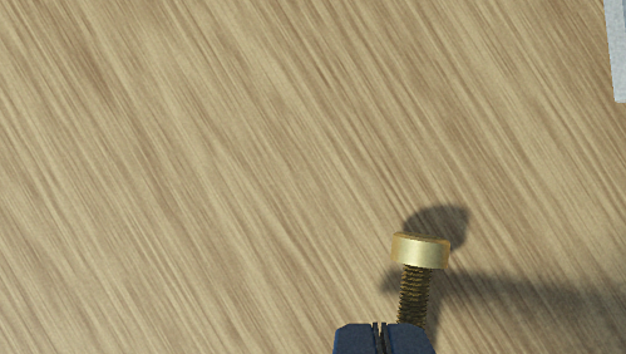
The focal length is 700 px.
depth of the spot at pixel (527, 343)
The camera sees the spot at pixel (527, 343) at a depth of 150 millimetres.
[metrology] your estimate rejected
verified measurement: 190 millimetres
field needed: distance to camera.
The z-distance from the camera to the spot at pixel (527, 343) is 190 millimetres.
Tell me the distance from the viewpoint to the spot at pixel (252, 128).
The spot at pixel (252, 128) has a depth from the camera of 187 millimetres.
